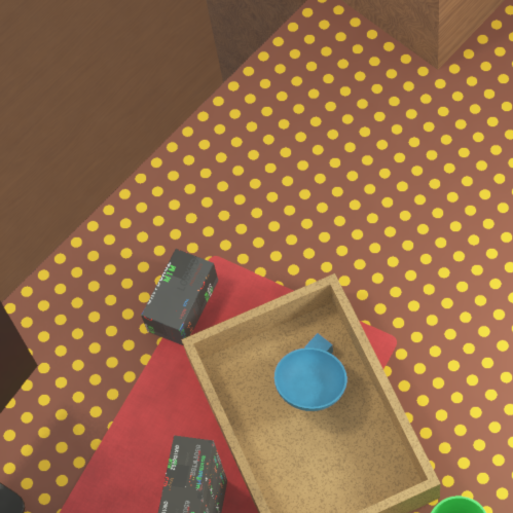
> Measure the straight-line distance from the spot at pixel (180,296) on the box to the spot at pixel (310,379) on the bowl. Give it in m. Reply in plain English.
I get 0.24 m.
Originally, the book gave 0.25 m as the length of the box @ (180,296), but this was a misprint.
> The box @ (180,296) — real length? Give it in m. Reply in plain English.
0.14 m or so.
